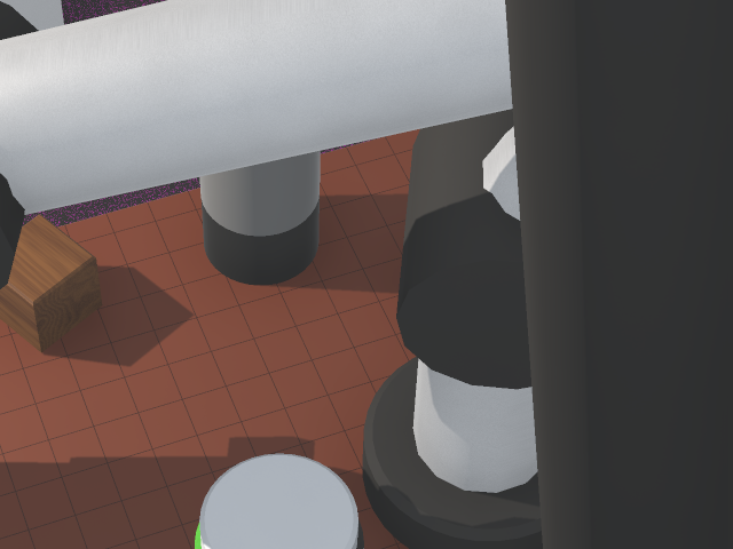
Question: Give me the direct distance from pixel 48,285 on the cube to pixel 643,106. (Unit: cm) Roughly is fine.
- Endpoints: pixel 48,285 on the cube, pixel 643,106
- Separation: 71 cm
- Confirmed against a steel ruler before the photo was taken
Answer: 71

